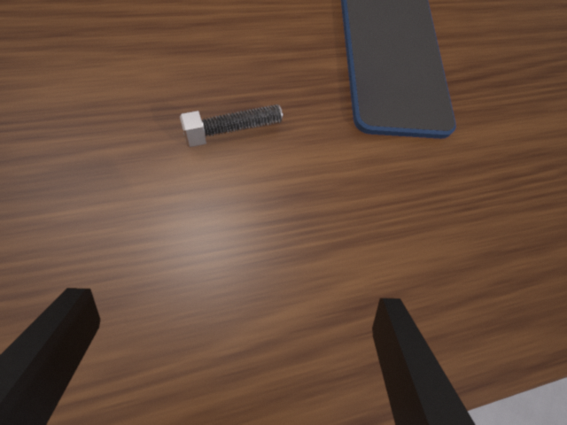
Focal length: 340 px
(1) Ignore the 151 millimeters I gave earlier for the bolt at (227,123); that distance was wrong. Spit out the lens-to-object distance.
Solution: Around 204 millimeters.
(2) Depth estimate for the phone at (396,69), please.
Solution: Its depth is about 243 millimeters.
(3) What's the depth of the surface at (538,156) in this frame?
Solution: Somewhere near 244 millimeters.
